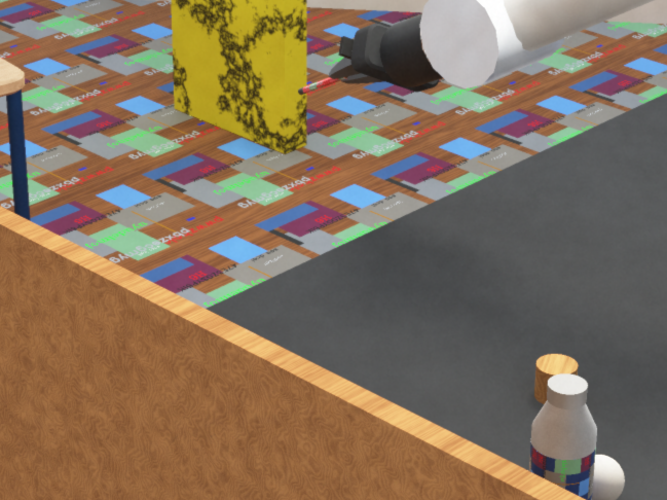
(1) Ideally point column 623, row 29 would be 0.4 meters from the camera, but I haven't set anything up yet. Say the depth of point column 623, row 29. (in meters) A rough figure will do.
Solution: 4.9
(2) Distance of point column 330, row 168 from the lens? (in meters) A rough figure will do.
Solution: 4.1
